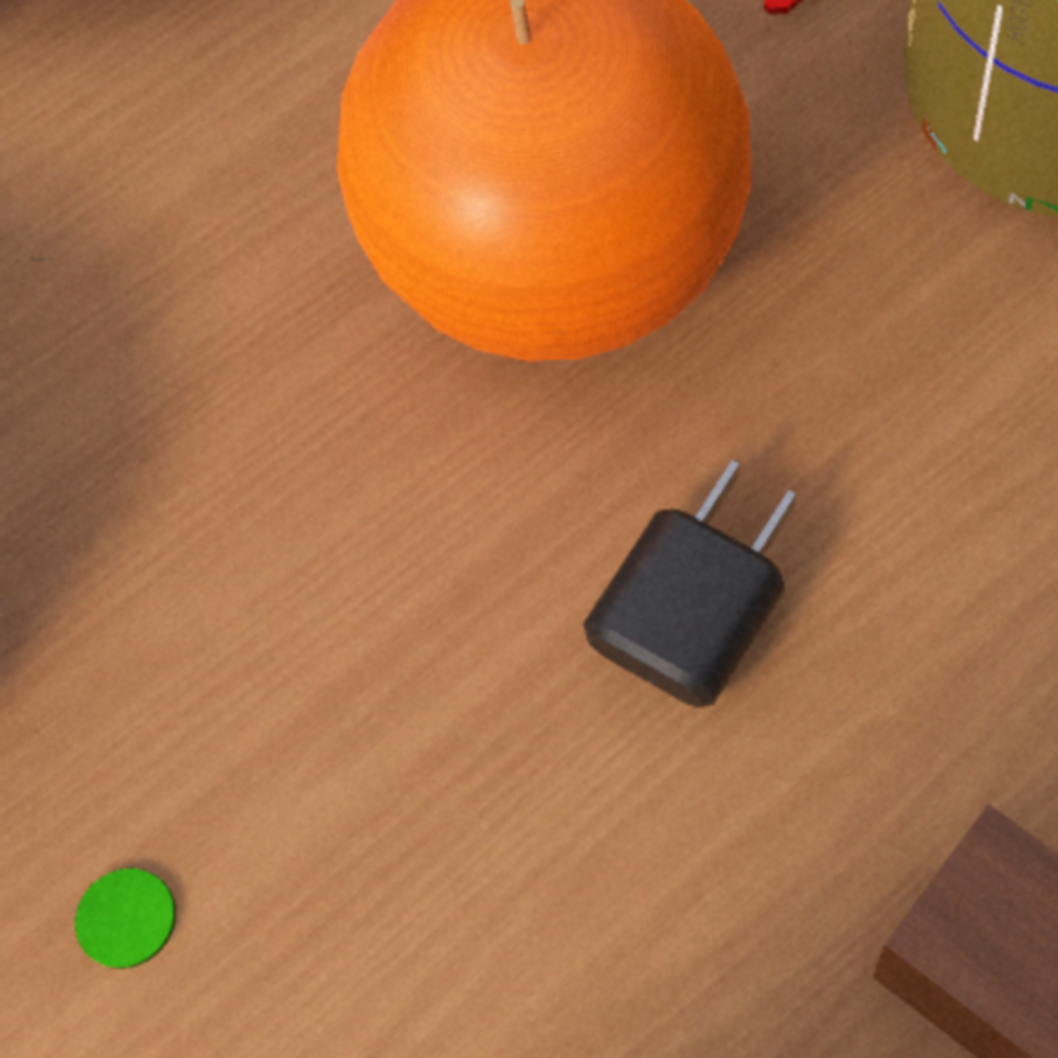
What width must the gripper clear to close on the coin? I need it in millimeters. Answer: 18
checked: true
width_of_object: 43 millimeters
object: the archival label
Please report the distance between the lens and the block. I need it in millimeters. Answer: 309
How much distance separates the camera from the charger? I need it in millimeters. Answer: 353
